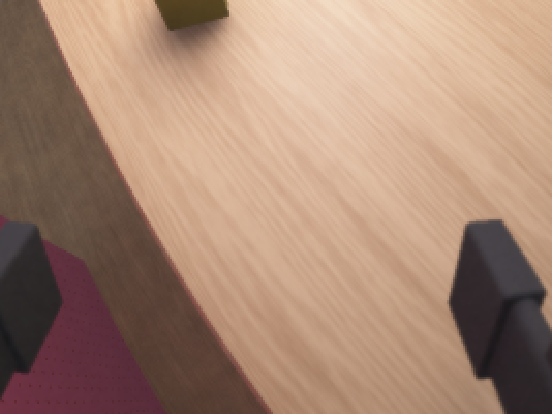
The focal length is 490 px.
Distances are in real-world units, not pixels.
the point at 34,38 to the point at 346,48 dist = 1.407 m
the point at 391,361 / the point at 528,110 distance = 0.108 m
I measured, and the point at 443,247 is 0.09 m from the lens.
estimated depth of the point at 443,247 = 0.09 m
